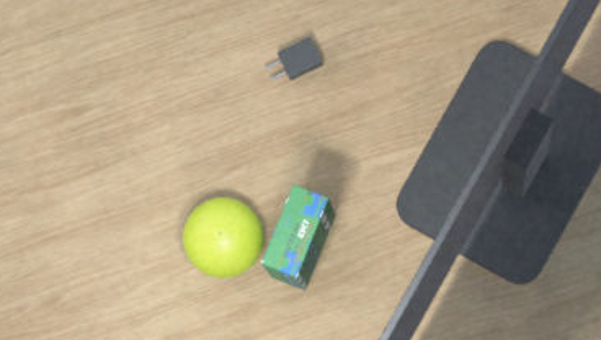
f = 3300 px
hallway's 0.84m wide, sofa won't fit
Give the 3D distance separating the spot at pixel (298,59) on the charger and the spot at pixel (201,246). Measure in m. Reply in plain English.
From the spot at pixel (298,59) on the charger to the spot at pixel (201,246) it is 0.23m.
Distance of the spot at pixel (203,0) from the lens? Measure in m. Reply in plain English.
Along the camera's viewing axis, the spot at pixel (203,0) is 3.49m out.
